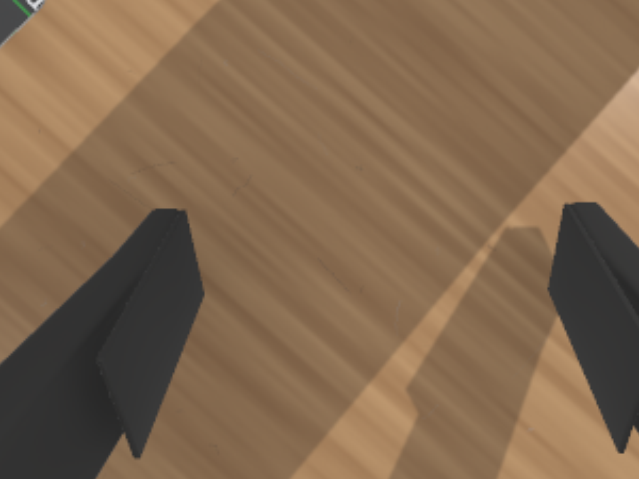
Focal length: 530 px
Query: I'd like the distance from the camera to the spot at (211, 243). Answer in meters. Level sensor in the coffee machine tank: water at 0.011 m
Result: About 0.128 m.
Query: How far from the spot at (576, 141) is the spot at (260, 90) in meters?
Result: About 0.074 m.
